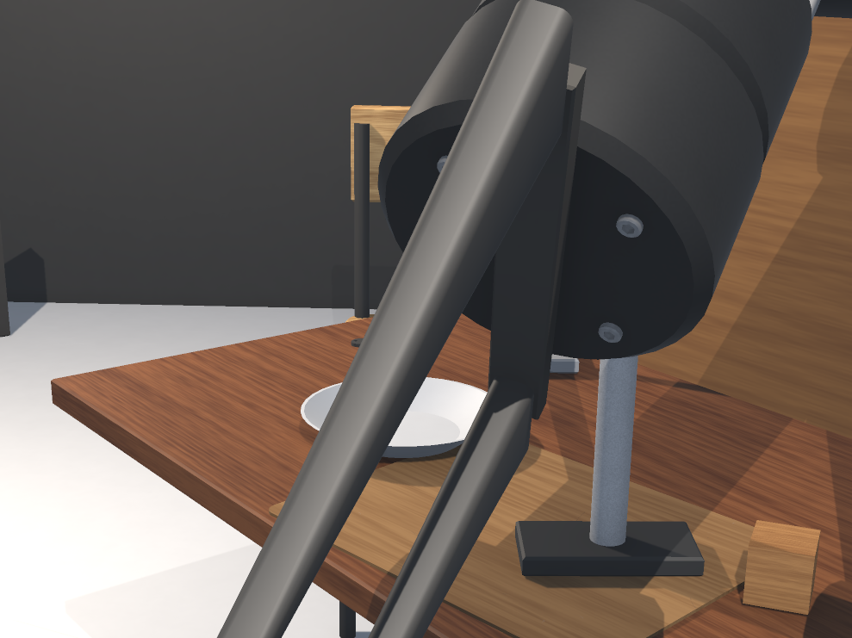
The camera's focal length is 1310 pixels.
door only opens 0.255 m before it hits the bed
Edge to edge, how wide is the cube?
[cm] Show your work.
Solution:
Depth ≈ 85.9 cm
Edge pixels: (747, 561), (815, 572)
Span in pixels = √((815 − 747)² + (572 − 561)²) = 69 px
True span = depth × span in pixels ÷ focal length = 85.9 × 69 ÷ 1310 = 4.5 cm
